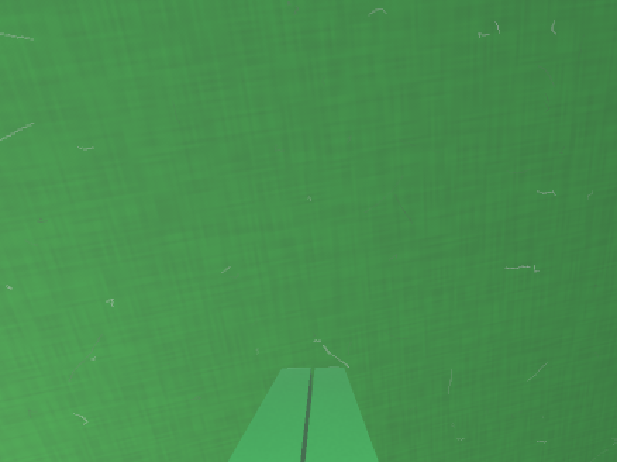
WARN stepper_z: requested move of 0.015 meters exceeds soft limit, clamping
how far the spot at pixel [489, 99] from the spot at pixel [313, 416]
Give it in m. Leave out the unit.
0.222
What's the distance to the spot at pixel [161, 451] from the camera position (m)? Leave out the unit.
0.351
